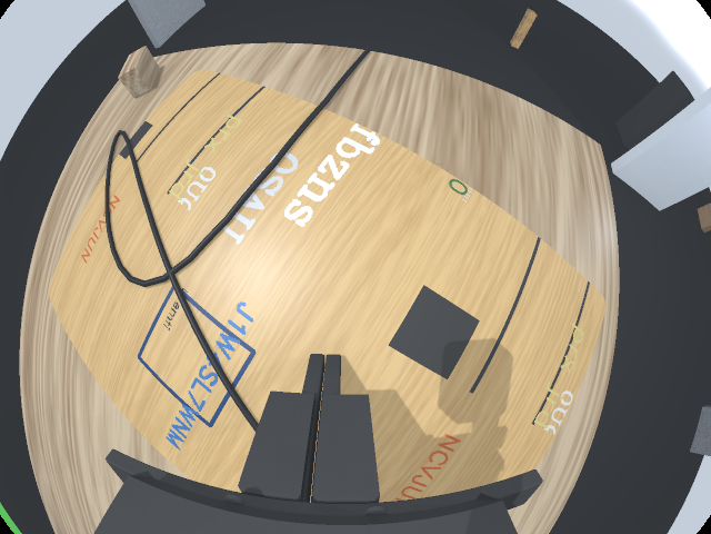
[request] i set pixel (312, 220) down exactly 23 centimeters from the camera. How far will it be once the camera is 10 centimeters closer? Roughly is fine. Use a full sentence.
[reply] Going by the figure you gave, it's 13 centimeters.
